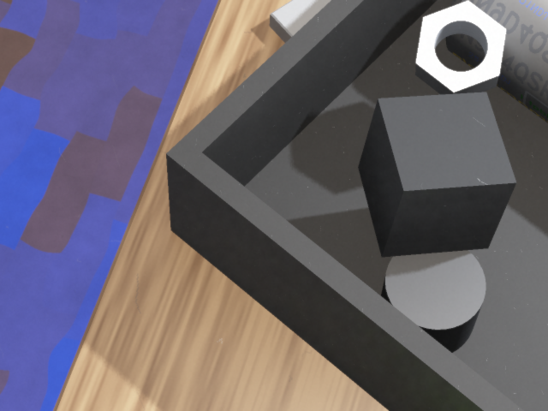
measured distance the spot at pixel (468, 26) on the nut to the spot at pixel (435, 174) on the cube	9 cm.
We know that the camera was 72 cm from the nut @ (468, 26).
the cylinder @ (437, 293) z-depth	69 cm.
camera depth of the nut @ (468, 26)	72 cm.
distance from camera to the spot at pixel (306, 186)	76 cm.
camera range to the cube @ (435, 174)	66 cm.
